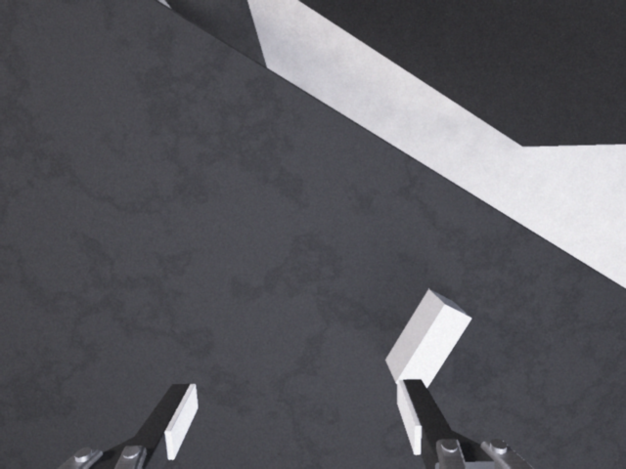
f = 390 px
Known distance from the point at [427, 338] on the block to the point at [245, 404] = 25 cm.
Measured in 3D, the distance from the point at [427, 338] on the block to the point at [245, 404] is 25 cm.
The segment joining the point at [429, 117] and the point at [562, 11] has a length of 74 cm.
